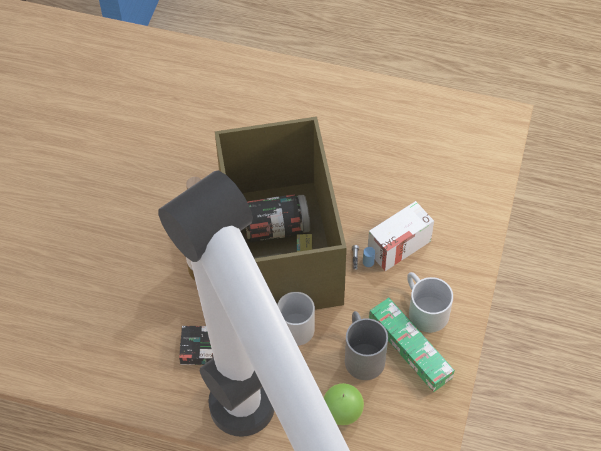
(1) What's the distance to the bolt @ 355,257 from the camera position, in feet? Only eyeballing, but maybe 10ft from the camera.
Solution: 8
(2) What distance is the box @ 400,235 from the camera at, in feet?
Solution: 8
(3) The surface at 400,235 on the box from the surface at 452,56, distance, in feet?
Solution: 5
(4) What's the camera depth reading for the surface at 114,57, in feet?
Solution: 9
